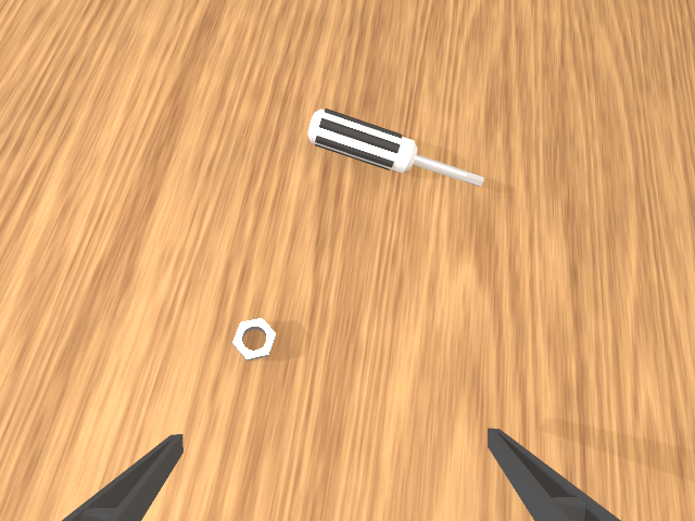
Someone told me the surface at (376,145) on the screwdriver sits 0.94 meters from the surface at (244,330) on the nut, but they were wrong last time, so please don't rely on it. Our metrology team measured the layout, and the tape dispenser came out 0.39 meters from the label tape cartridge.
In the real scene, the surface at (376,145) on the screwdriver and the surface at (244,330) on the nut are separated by 0.11 meters, point to point.
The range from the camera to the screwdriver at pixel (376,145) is 0.21 meters.
